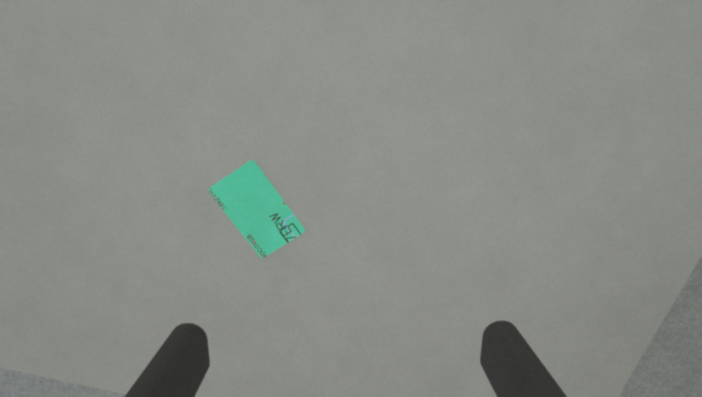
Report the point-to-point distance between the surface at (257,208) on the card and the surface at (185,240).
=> My estimate is 7.9 cm.
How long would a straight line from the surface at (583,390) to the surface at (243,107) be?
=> 48 cm
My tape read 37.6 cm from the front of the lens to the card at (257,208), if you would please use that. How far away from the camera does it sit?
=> The depth is 37.6 cm.
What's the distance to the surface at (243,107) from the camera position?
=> The camera is 35 cm from the surface at (243,107).
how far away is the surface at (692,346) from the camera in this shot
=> The depth is 128.9 cm.
